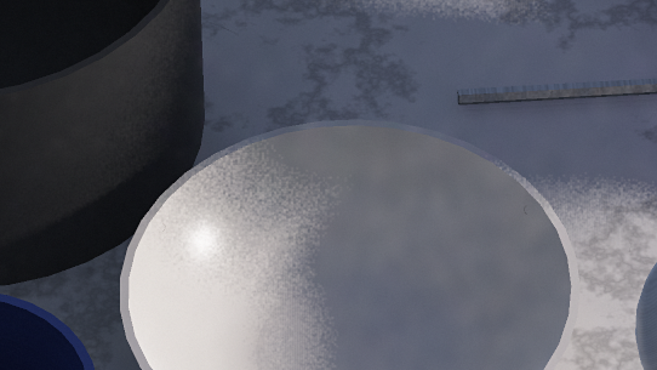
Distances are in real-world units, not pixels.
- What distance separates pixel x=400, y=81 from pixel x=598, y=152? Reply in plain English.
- About 3.2 inches.
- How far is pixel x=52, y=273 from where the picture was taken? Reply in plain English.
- The camera is 38.9 inches from pixel x=52, y=273.
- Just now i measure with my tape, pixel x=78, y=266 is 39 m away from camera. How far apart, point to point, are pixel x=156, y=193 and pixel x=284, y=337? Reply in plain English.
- I'd say 3.1 inches.
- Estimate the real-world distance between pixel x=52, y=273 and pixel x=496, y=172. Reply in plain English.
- Close to 6.4 inches.
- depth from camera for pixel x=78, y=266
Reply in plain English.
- About 39 inches, going by the photo. Is 39 m a typo?
